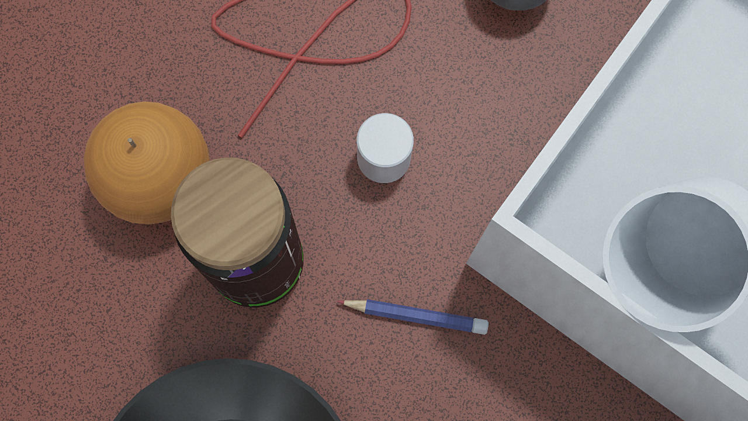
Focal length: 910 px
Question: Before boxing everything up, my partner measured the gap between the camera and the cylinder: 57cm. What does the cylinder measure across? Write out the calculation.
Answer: Distance = 57.0 cm (given)
Endpoints: (357, 148), (412, 148)
Size in the image = 412 - 357 = 55 px
Real size = distance * size in the image / focal length = 57.0 * 55 / 910 = 3.4 cm
